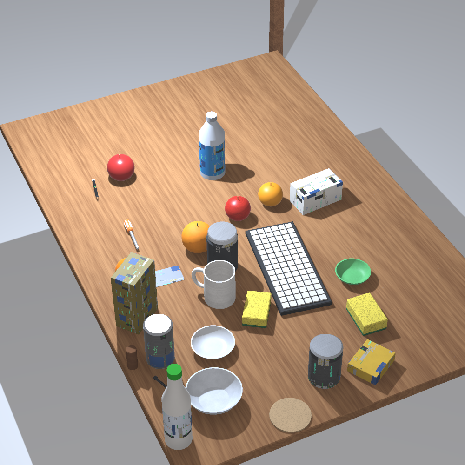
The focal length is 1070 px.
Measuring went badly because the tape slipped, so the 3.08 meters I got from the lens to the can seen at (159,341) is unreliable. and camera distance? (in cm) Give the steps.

True size ≈ 6.4 cm
Endpoints: (144, 342), (173, 340)
Apparent size = √((173 − 144)² + (342 − 340)²) = 29 px
Distance from the camera = focal length × true size ÷ apparent size = 1070 × 6.4 ÷ 29 = 236.1 cm
